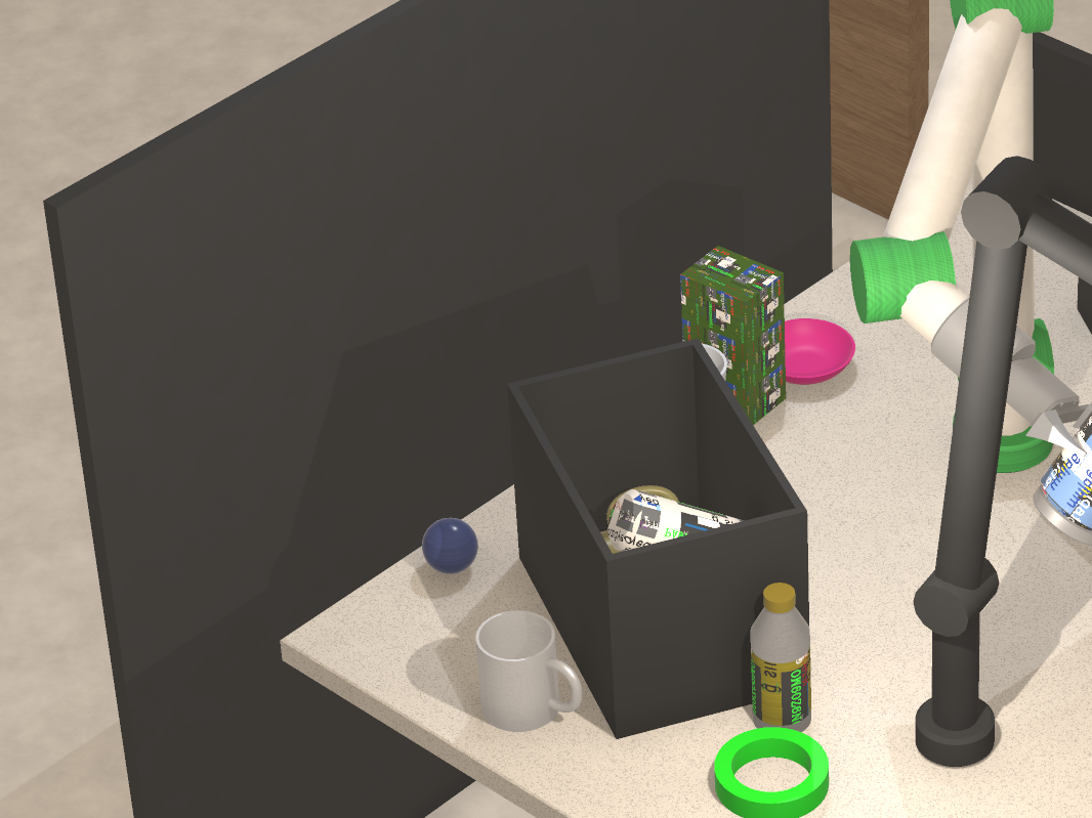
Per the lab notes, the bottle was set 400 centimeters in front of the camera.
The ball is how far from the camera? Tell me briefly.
424 centimeters from the camera.
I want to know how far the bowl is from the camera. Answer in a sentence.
It's 455 centimeters away.
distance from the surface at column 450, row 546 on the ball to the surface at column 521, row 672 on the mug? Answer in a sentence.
I get 25 centimeters.
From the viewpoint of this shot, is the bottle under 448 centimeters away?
yep
